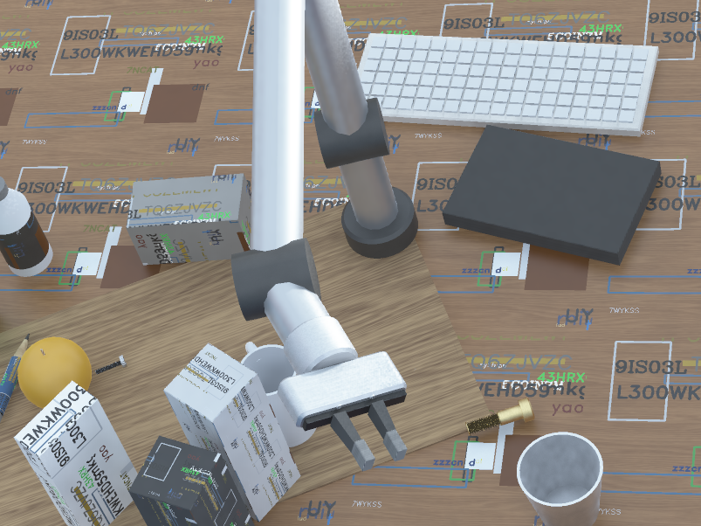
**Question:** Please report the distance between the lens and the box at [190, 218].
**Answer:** roughly 2.48 meters

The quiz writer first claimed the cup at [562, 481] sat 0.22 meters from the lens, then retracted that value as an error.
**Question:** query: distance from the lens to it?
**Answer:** roughly 2.25 meters

